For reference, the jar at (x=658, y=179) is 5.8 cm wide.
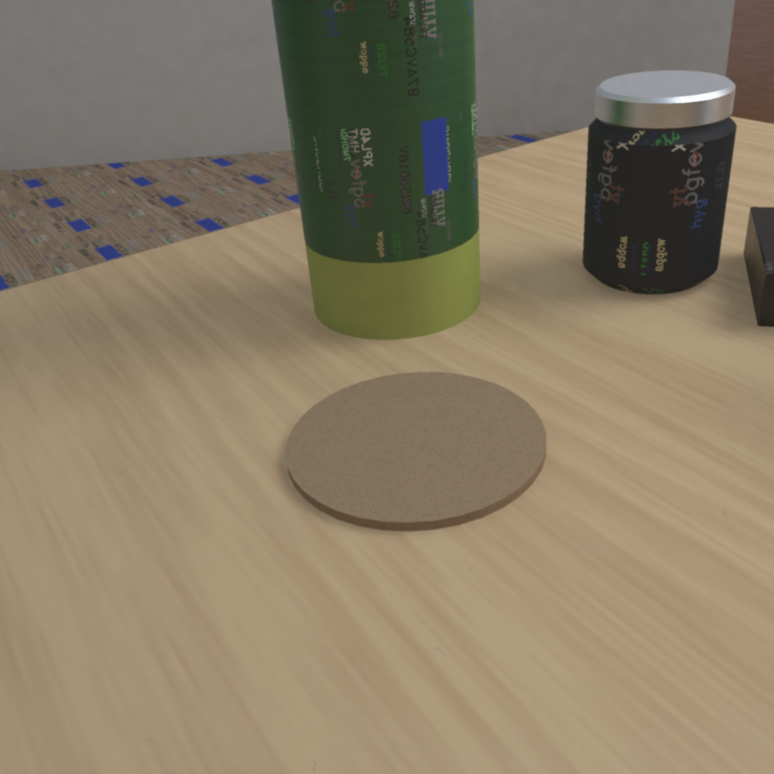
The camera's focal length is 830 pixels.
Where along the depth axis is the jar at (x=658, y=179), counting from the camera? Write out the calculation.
True size = 5.8 cm (given)
Opposite edges: (586, 177), (728, 185)
Size in the image = sqrt((728 - 586)^2 + (185 - 177)^2) = 142 px
Depth = focal length * true size / size in the image = 830 * 5.8 / 142 = 33.9 cm
